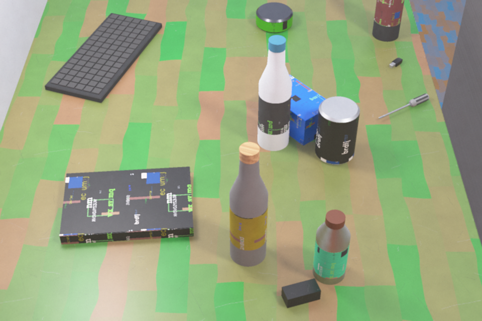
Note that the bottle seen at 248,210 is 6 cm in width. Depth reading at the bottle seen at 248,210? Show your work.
True size ≈ 6.0 cm, as given
Edges: (229, 204), (267, 204)
Size in the image = 267 - 229 = 38 px
Focal length ≈ 780 px
Distance = focal length · true size / size in the image = 780 · 6.0 / 38 = 123.2 cm
